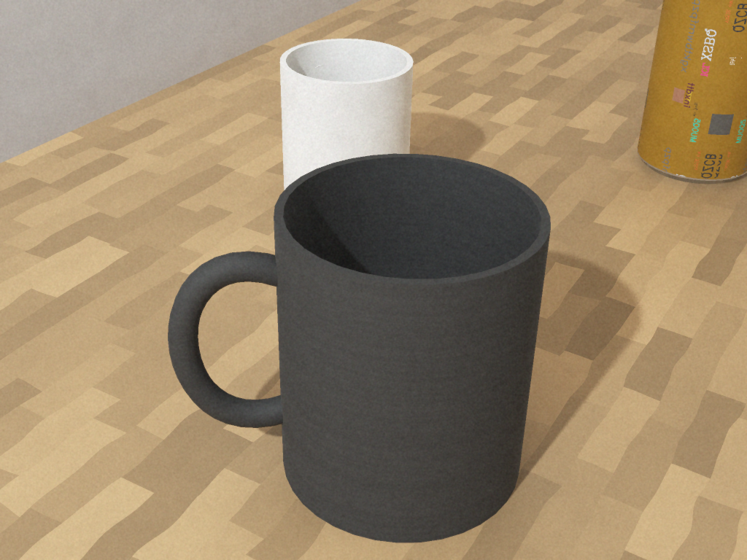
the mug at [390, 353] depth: 29.1 centimetres
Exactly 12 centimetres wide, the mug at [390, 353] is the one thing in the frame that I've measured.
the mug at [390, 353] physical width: 12 centimetres
